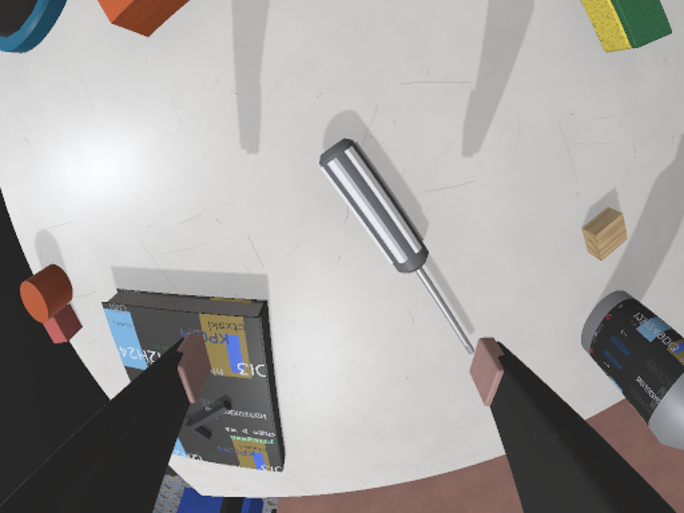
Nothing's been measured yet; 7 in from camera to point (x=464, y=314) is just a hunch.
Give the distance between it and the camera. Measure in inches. Close to 8.1 in.
